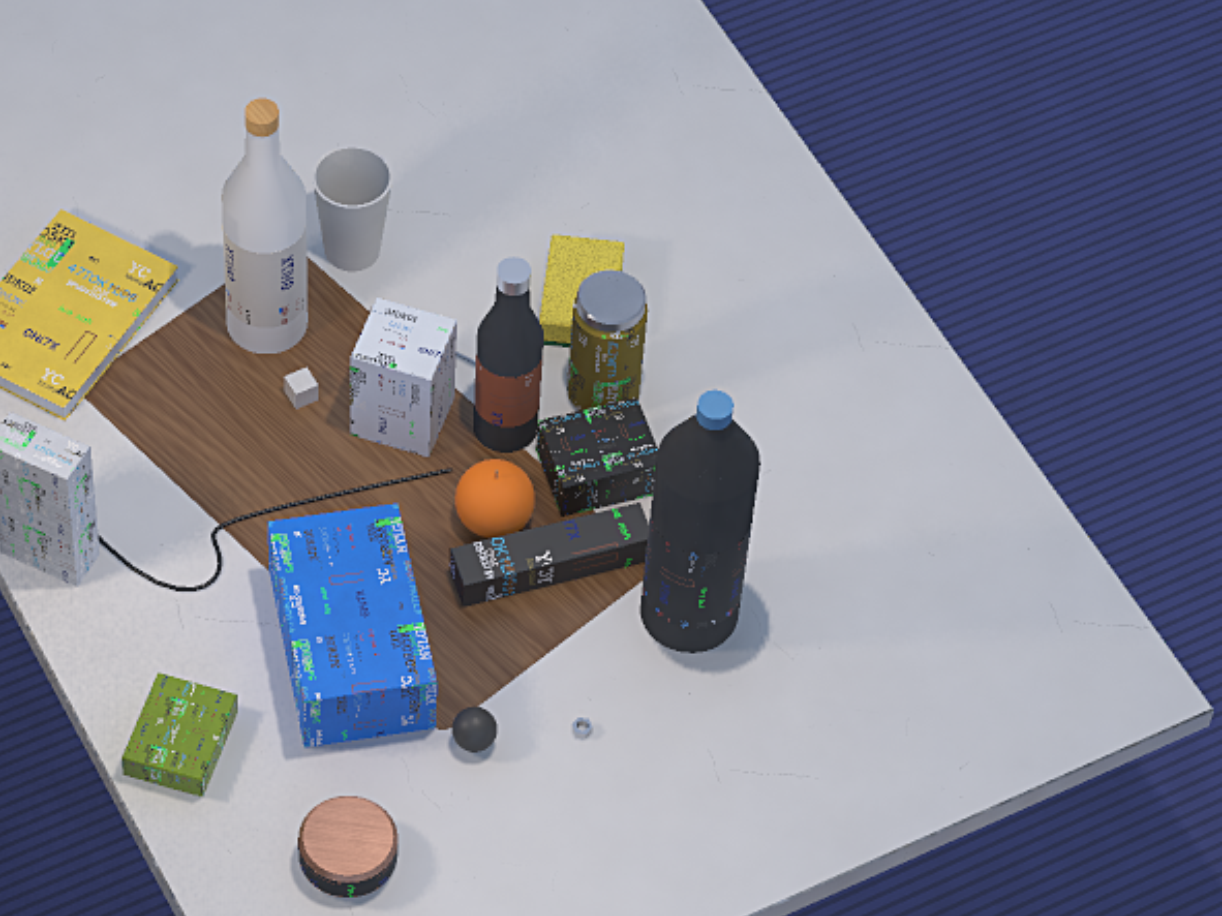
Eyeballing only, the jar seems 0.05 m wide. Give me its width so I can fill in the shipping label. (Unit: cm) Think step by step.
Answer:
Distance: about 366.9 cm
Edges: (570, 338), (644, 344)
Apparent span = sqrt((644 - 570)^2 + (344 - 338)^2) = 74 px
Focal length: about 4070 px
Real span = distance * apparent span / focal length = 366.9 * 74 / 4070 = 6.7 cm
